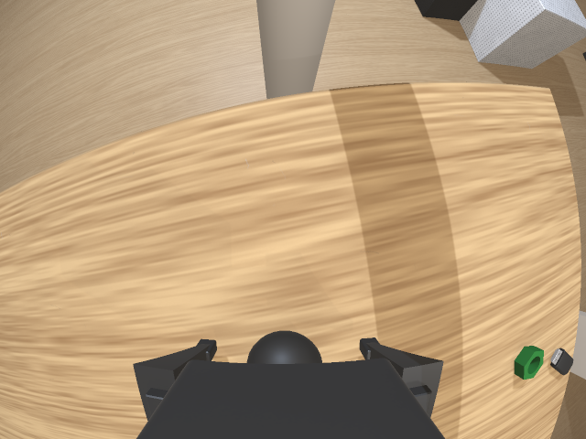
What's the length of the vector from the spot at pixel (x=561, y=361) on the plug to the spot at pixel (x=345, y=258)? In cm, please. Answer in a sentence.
Going straight from the spot at pixel (x=561, y=361) on the plug to the spot at pixel (x=345, y=258) covers 25.1 cm.
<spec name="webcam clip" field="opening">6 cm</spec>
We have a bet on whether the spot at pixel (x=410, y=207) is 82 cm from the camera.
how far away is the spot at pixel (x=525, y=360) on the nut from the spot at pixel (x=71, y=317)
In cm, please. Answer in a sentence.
The spot at pixel (x=525, y=360) on the nut and the spot at pixel (x=71, y=317) are 34.4 cm apart.
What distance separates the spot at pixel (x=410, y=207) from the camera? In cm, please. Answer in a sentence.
The camera is separated from the spot at pixel (x=410, y=207) by 15.7 cm.
